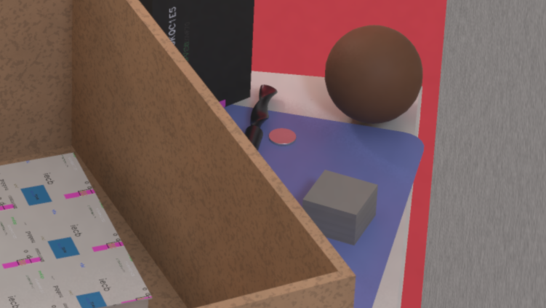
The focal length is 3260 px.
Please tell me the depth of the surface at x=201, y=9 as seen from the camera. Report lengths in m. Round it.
2.2
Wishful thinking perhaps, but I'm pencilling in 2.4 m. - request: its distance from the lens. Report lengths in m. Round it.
2.2
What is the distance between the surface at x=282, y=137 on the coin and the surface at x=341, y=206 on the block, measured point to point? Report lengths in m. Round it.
0.1
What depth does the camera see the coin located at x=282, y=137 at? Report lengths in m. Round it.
2.2
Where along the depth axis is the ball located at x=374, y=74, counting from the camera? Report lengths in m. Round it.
2.2
